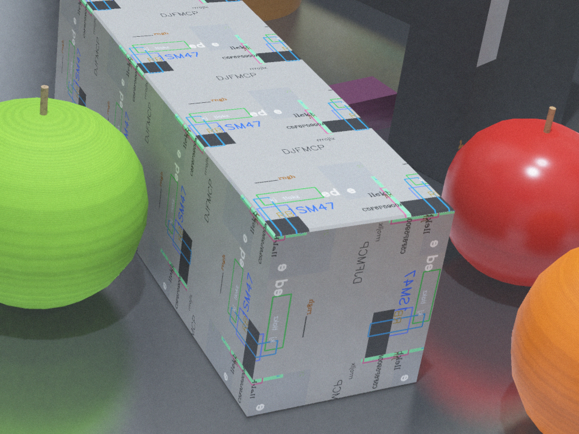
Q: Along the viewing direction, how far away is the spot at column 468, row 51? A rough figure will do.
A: about 60 centimetres
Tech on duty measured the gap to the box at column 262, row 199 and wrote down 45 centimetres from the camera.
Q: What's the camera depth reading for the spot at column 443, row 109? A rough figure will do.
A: about 61 centimetres
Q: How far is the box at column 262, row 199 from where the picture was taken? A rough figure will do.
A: 45 centimetres
